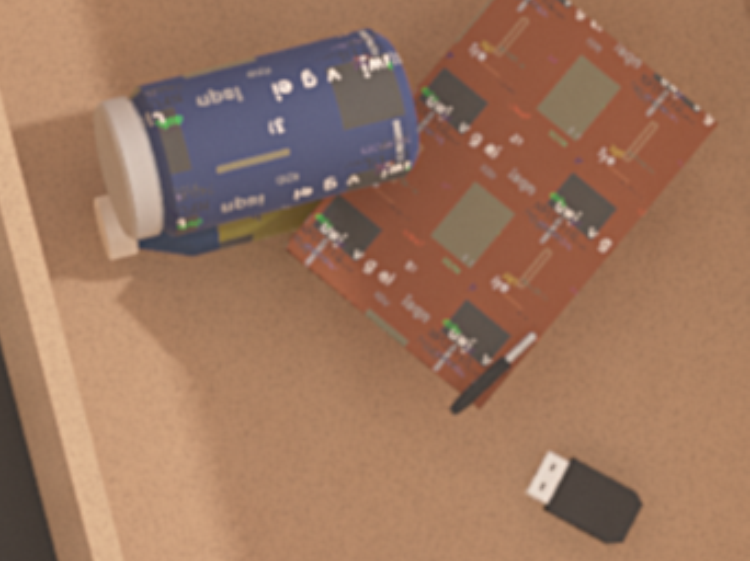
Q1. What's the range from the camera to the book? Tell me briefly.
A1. Somewhere near 1.88 m.

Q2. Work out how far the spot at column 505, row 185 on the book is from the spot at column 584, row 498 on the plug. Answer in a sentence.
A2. I get 0.16 m.

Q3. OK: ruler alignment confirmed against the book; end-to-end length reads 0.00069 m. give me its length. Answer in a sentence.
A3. 0.00069 m can't be right. It looks like about 0.17 m.

